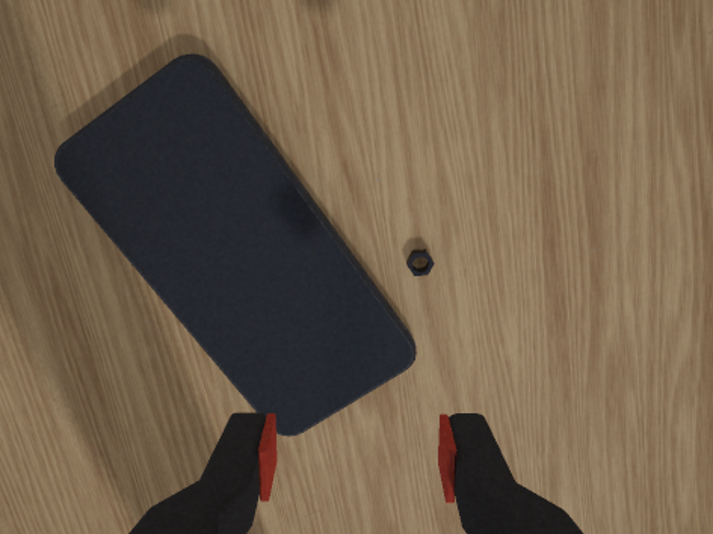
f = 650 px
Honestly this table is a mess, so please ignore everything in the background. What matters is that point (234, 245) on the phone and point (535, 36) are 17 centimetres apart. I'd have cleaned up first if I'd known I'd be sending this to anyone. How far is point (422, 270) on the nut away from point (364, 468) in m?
0.123m.

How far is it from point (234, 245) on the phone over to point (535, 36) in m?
0.17m.

